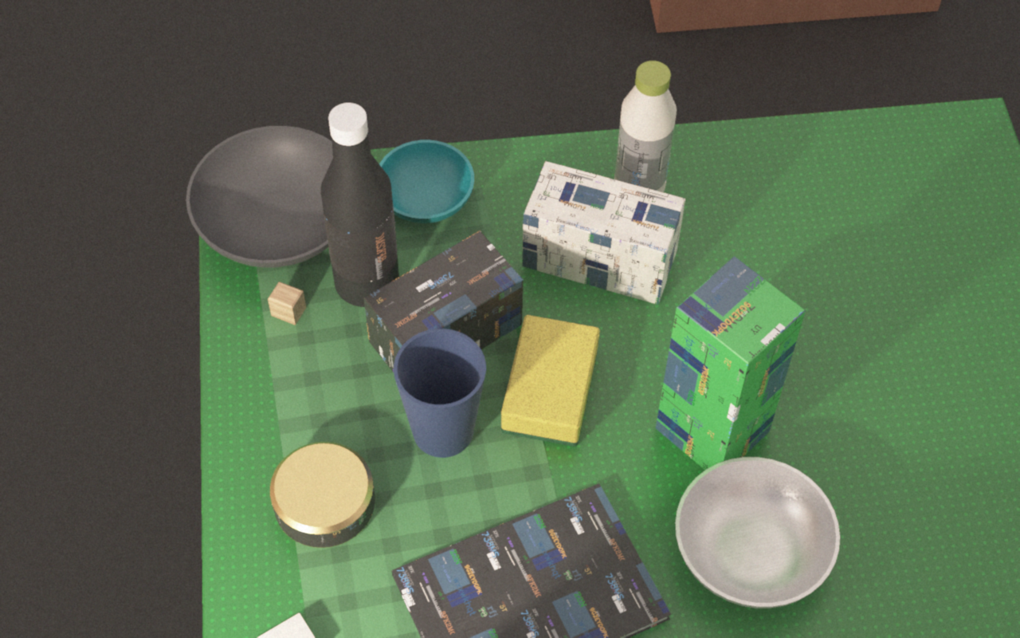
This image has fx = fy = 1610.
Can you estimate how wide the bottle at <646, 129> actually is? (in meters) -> 0.05 metres
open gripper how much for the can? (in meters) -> 0.08 metres
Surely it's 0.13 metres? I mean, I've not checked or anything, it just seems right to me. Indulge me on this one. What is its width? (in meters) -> 0.08 metres
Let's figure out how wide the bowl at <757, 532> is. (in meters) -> 0.13 metres
